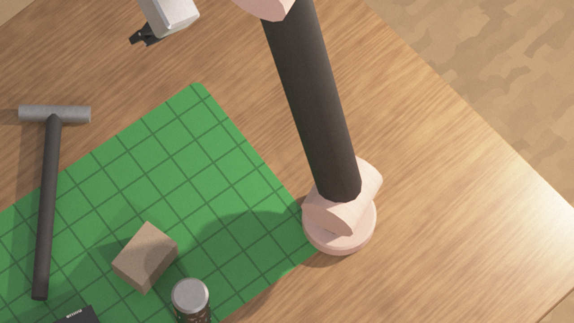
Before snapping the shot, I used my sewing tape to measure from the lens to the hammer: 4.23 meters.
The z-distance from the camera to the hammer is 4.23 meters.
